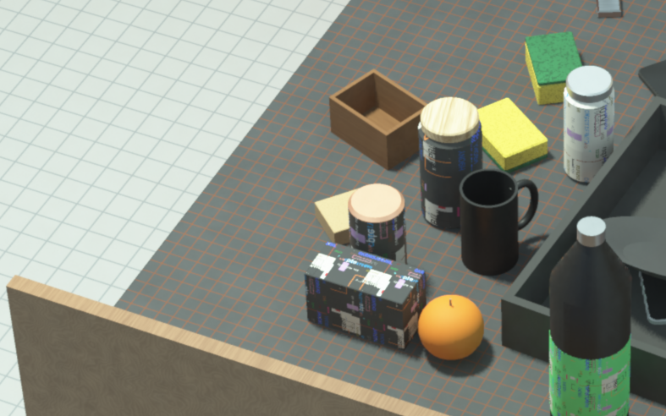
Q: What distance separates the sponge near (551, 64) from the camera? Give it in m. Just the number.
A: 4.15
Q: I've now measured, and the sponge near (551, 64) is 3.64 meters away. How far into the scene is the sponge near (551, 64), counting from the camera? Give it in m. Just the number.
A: 3.64
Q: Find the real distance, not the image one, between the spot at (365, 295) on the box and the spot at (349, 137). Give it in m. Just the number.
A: 0.31
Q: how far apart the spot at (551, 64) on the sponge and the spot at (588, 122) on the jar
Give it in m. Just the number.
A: 0.18
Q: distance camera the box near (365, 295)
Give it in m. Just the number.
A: 3.34
